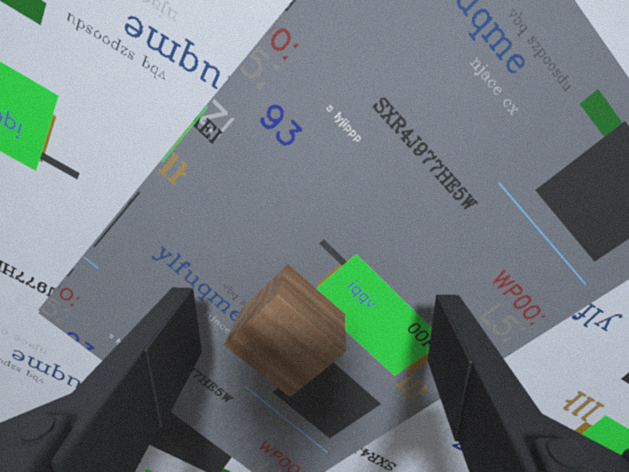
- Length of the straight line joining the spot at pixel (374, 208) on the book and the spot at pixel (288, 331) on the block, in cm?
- 4.6 cm
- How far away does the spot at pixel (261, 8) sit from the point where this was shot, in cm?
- 12 cm
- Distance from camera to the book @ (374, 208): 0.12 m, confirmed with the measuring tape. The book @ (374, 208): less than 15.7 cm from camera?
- yes
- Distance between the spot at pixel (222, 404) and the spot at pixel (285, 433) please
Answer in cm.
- 3 cm
